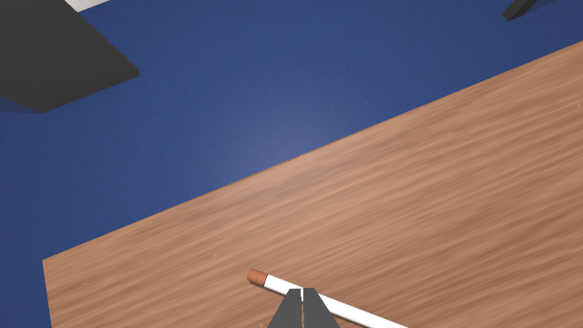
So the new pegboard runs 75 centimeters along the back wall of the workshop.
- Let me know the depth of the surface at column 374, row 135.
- around 23.4 centimeters
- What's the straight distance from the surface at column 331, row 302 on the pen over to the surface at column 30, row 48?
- around 143.9 centimeters
